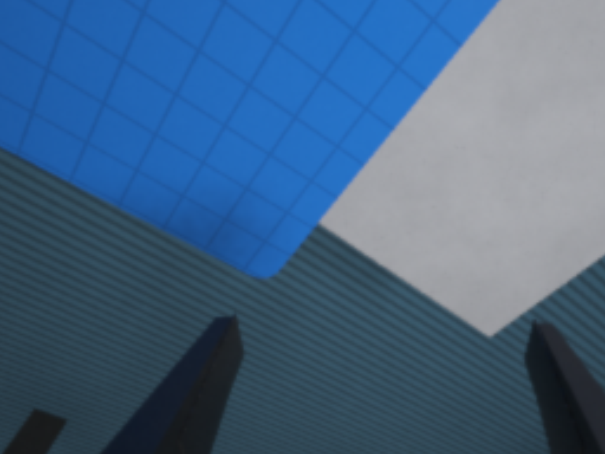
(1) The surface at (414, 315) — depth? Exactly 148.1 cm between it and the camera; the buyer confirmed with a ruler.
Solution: 148.1 cm.
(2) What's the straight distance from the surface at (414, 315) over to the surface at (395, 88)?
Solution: 130.6 cm.
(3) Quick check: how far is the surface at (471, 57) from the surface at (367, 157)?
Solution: 9.2 cm.
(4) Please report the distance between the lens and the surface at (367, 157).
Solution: 30.8 cm.
